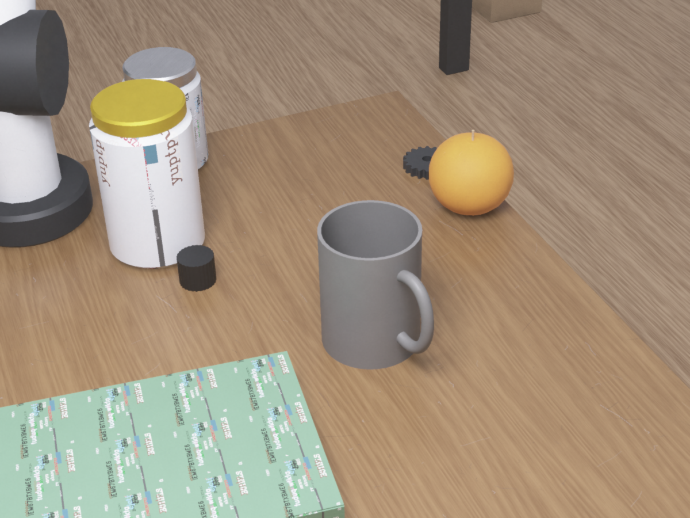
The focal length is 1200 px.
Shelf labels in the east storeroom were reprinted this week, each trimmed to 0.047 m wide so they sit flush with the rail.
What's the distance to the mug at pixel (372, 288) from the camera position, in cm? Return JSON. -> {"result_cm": 91.6}
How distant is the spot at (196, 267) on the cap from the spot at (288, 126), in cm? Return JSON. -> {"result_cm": 29.4}
